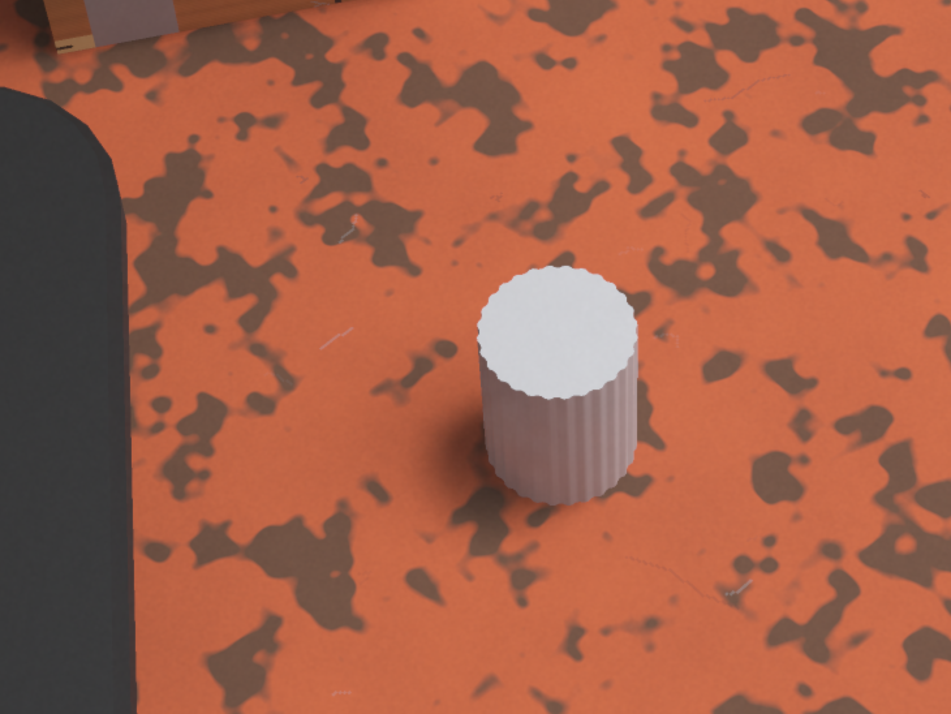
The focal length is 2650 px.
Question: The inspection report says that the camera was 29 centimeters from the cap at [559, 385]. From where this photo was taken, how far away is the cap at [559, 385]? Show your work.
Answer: Depth = 29.0 cm (your figure)
There's nothing to calculate: the depth is 29.0 cm.
